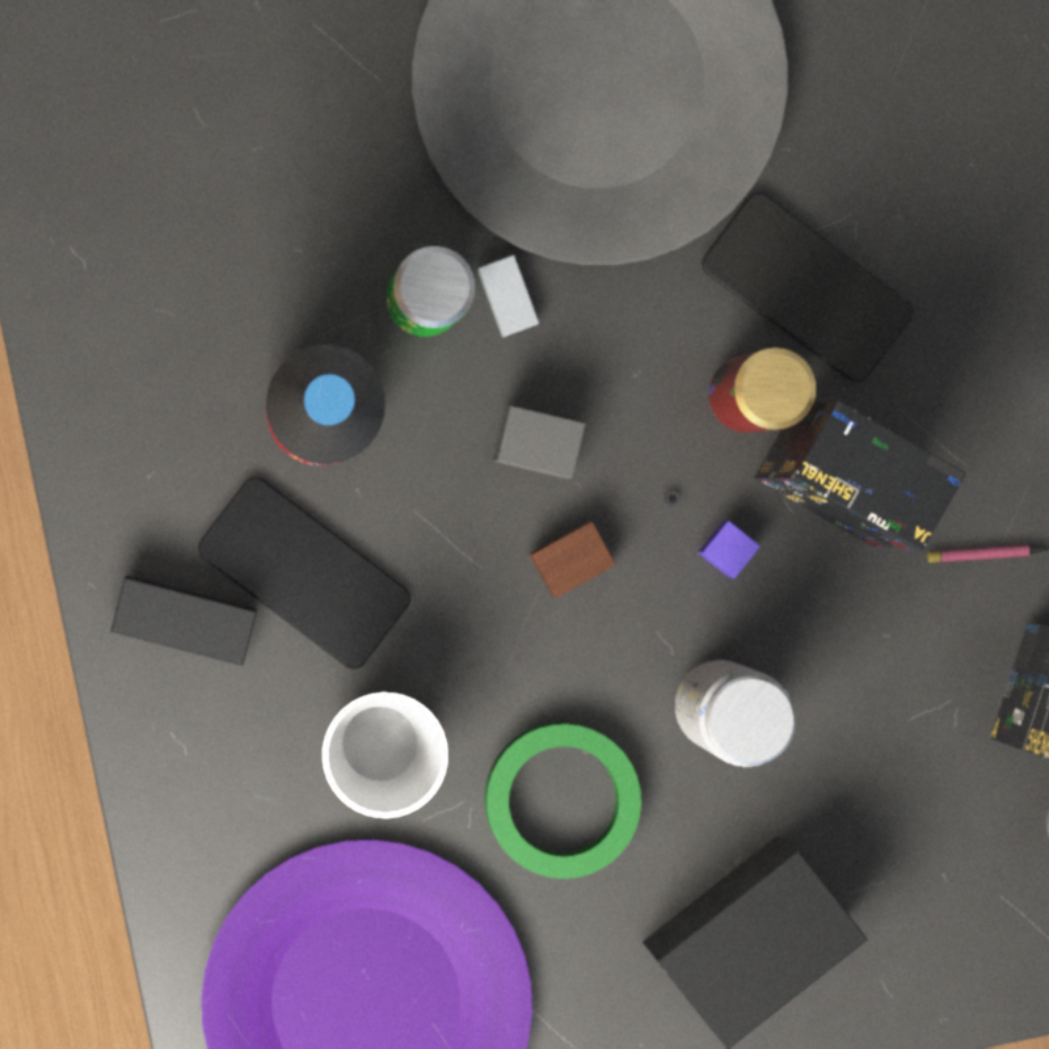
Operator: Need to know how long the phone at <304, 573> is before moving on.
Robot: 14 centimeters
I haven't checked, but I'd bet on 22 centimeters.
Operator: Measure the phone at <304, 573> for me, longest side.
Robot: 14 centimeters
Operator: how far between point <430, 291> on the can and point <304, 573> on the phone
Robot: 24 centimeters
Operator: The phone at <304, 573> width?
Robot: 7 centimeters
